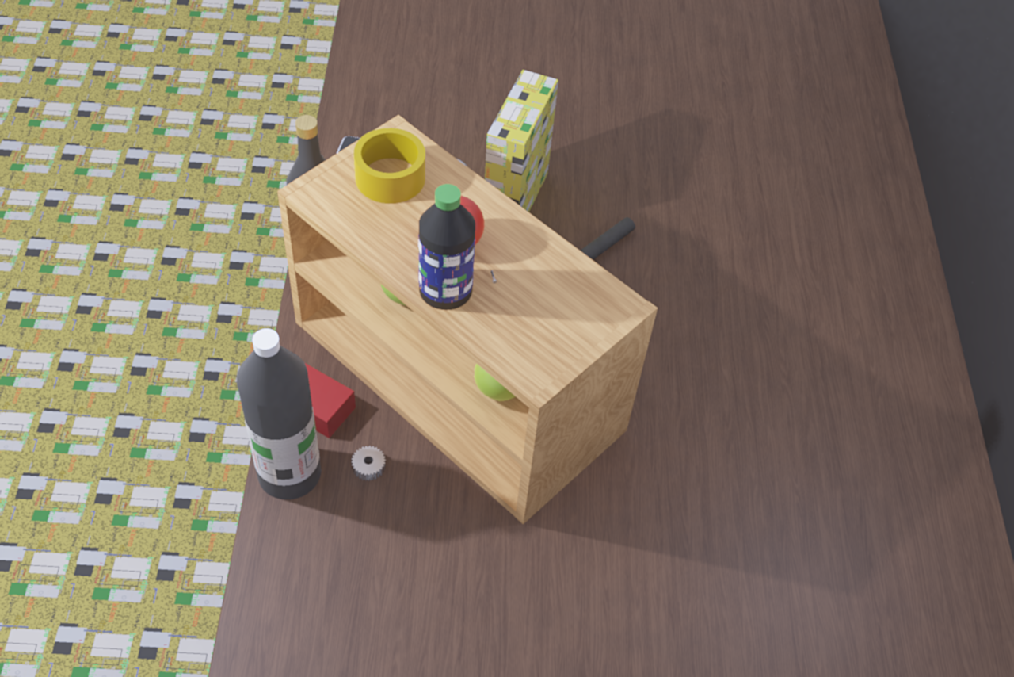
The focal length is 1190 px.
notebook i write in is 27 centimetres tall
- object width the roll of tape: 9 centimetres
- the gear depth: 165 centimetres
